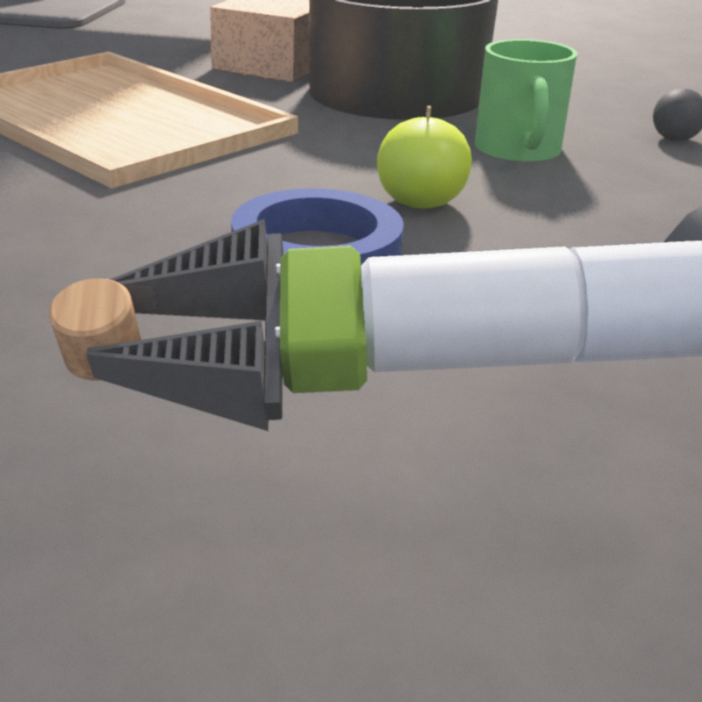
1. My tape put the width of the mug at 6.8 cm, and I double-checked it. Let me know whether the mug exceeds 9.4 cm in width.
No
